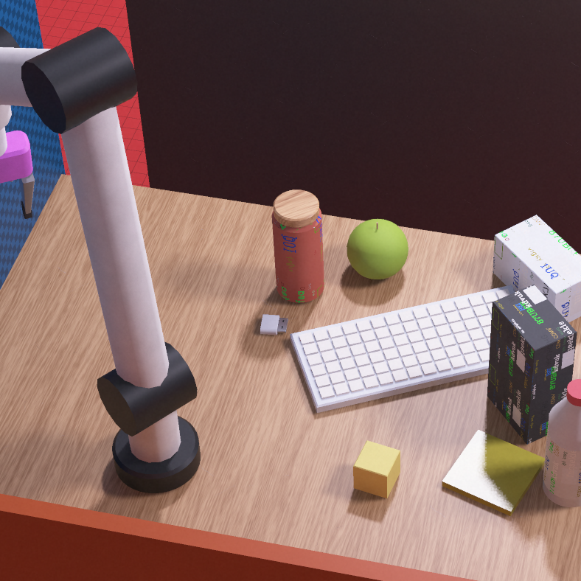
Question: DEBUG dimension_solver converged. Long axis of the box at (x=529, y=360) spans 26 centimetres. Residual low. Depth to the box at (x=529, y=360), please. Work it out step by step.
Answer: Actual size ≈ 26.0 cm, as given
Edge pixels: (527, 444), (536, 287)
Size in the image = √((536 − 527)² + (444 − 287)²) = 157 px
Focal length ≈ 1800 px
Distance = focal length × actual size / size in the image = 1800 × 26.0 / 157 = 298.1 cm
